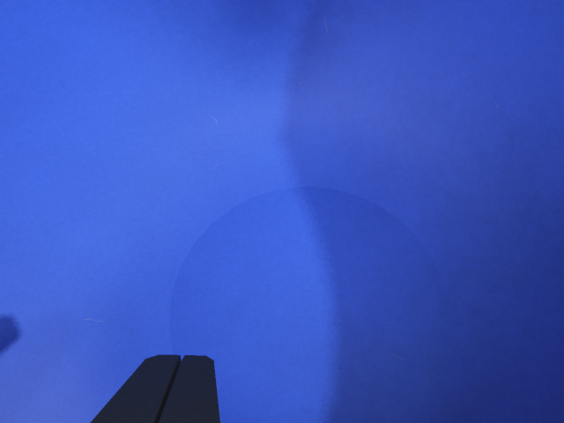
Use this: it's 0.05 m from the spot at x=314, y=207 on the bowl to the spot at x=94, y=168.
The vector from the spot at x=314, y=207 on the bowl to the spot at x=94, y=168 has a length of 0.05 m.
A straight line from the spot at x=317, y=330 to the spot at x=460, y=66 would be 0.07 m long.
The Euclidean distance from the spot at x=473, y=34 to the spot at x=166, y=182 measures 0.07 m.
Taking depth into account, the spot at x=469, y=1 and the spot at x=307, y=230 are 0.06 m apart.
